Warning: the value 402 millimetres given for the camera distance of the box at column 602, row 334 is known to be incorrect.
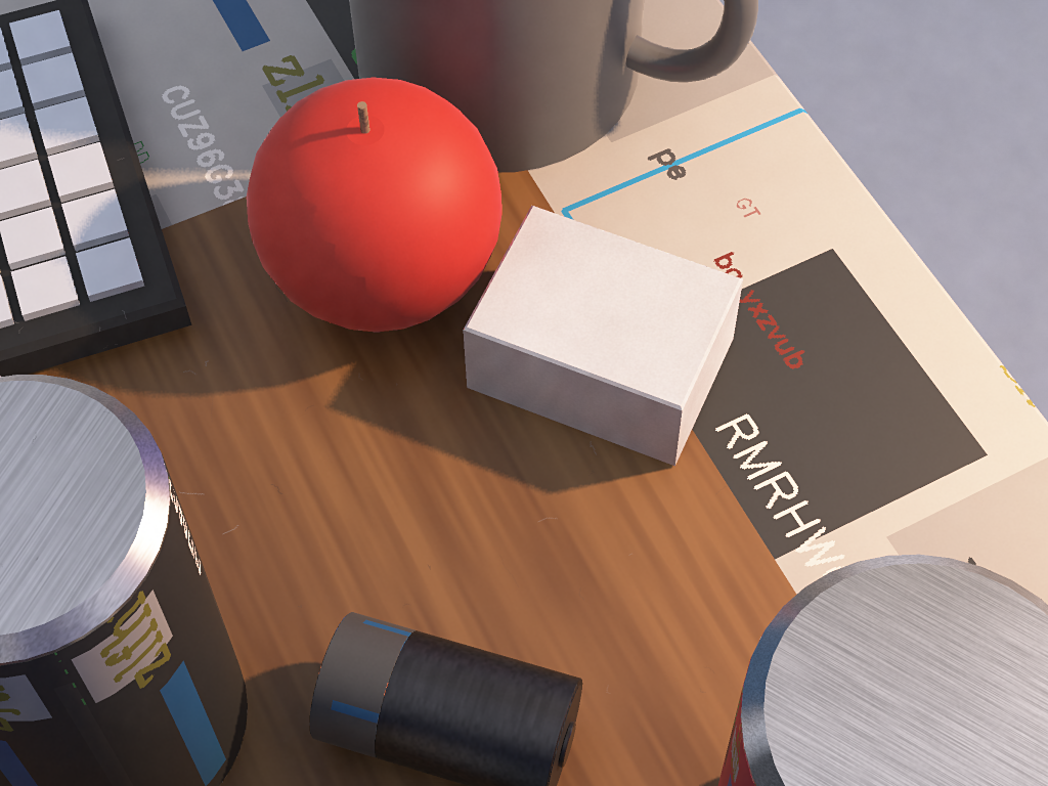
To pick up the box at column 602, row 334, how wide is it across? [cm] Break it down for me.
Distance from the camera ≈ 50.1 cm
Edge pixels: (485, 288), (715, 375)
Span in the image = √((715 - 485)² + (375 - 288)²) = 246 px
Focal length ≈ 1810 px
Real span = distance from the camera · span in the image / focal length = 50.1 · 246 / 1810 = 6.8 cm
